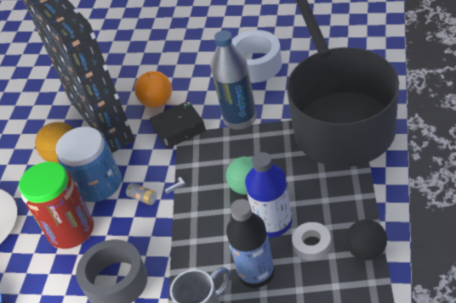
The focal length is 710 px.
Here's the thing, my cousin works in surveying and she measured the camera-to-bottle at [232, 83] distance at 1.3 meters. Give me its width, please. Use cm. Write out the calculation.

Depth = 130.0 cm (given)
Opposite edges: (214, 83), (248, 76)
Span in pixels = √((248 − 214)² + (83 − 76)²) = 35 px
True span = depth × span in pixels / focal length = 130.0 × 35 / 710 = 6.4 cm
